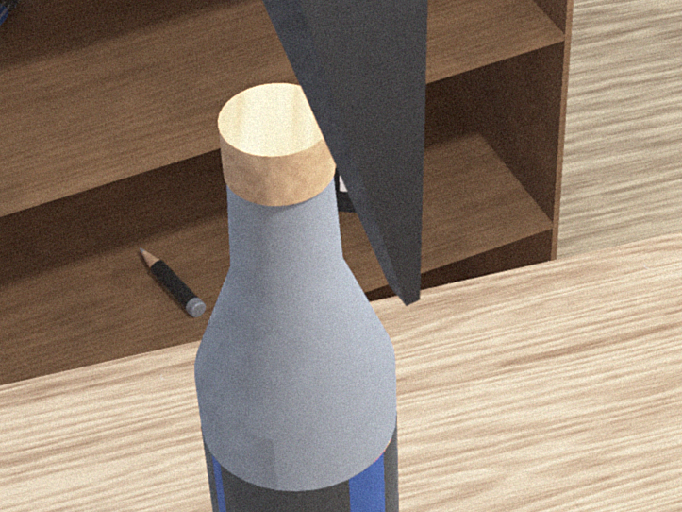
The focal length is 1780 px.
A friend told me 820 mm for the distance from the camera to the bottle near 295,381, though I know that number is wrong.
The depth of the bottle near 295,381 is 498 mm.
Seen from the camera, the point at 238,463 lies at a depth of 521 mm.
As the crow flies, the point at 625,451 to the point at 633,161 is 1282 mm.
